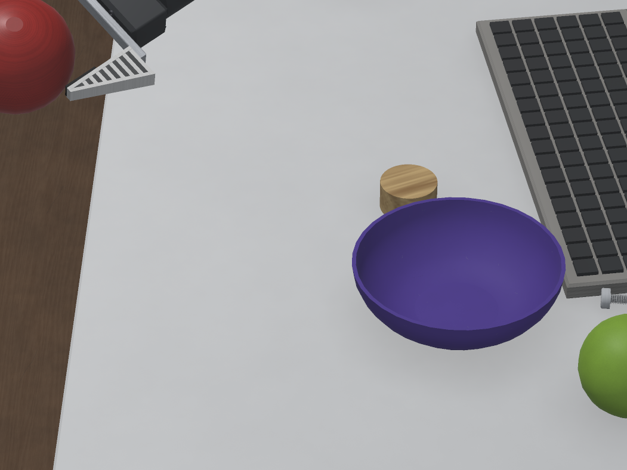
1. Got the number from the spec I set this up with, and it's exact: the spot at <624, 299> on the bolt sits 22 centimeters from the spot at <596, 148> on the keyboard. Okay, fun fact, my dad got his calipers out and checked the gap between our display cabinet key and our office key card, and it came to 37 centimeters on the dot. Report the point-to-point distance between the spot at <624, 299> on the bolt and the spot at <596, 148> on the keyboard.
22 centimeters.
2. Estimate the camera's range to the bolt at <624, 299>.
245 centimeters.
